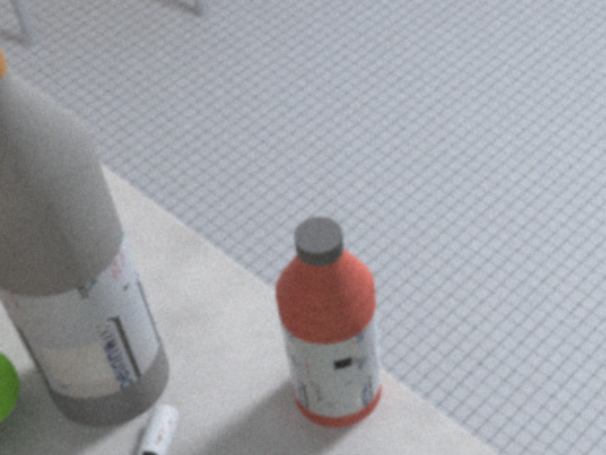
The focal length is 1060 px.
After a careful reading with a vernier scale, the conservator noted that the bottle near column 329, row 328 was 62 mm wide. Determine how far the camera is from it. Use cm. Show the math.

Physical span ≈ 6.2 cm (from the question)
Opposite edges: (282, 327), (376, 316)
Apparent span = √((376 − 282)² + (327 − 316)²) = 95 px
Depth = focal length × physical span / apparent span = 1060 × 6.2 / 95 = 69.2 cm
